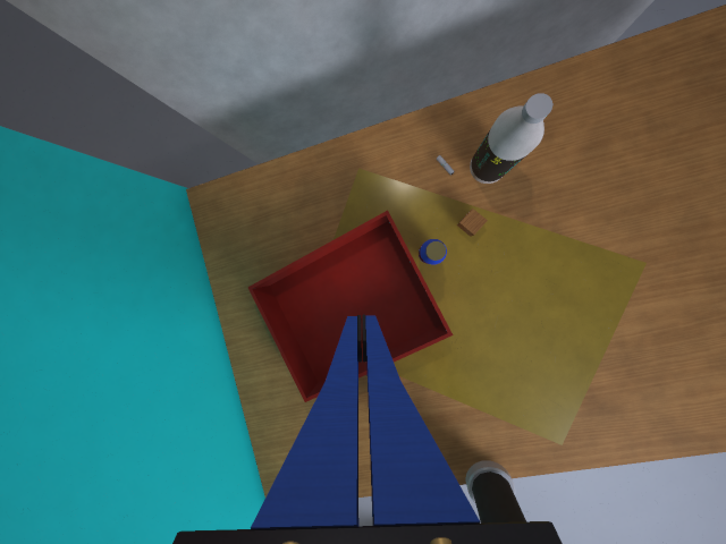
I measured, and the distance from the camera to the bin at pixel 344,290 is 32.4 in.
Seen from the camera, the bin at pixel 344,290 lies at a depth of 32.4 in.
